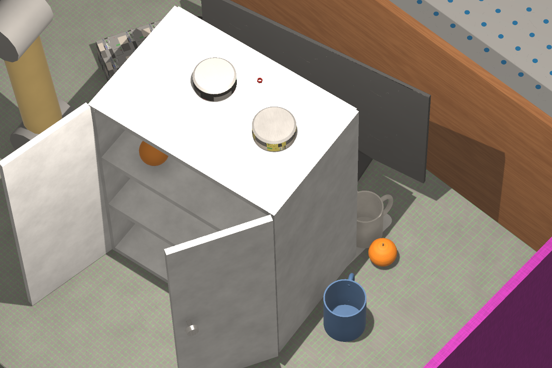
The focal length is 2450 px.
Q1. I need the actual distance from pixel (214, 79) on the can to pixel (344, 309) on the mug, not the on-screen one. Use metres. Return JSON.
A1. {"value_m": 0.67}

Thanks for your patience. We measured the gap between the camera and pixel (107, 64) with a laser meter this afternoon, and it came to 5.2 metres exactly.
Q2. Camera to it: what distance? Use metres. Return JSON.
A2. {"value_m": 5.2}

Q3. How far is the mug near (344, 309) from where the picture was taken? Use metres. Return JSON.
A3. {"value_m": 4.96}

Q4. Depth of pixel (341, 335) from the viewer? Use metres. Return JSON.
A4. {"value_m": 4.9}

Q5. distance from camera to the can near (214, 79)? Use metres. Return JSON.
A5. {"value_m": 4.57}

